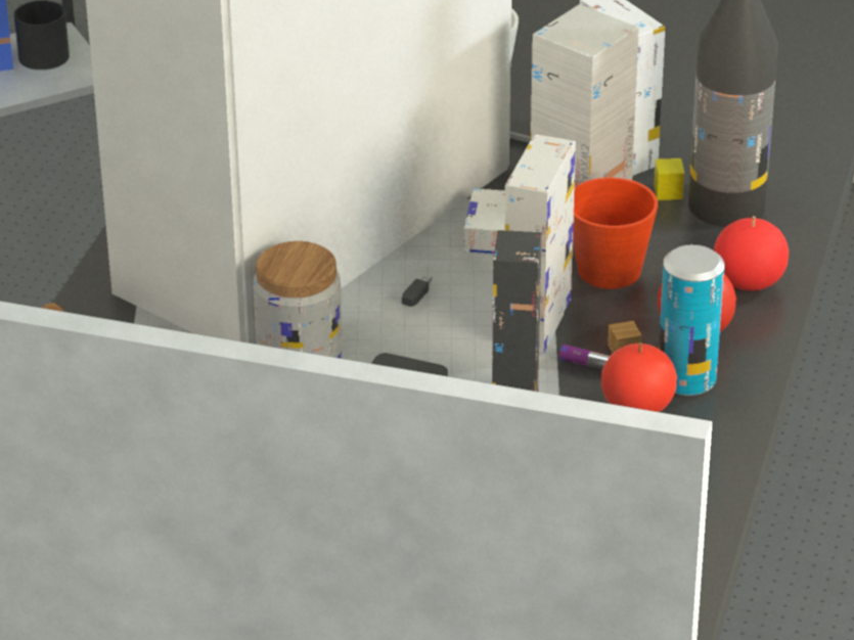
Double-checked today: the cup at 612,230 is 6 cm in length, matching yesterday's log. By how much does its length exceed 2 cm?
4 cm

